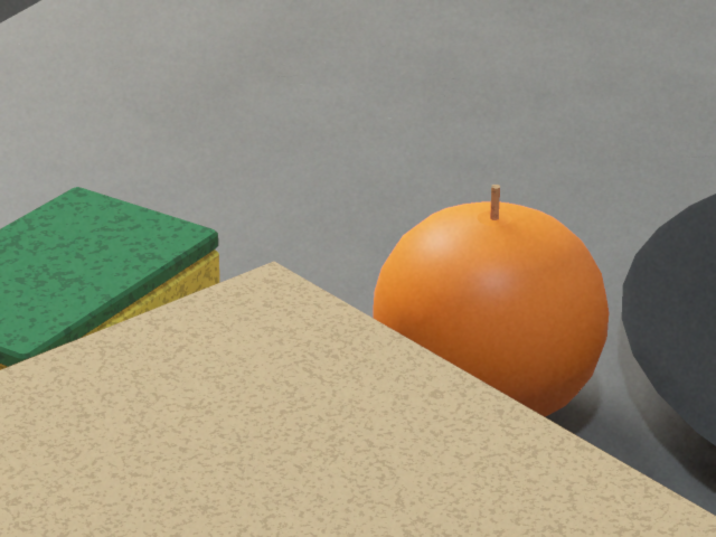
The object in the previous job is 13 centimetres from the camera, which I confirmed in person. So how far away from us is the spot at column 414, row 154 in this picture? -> I'd say 71.3 centimetres.
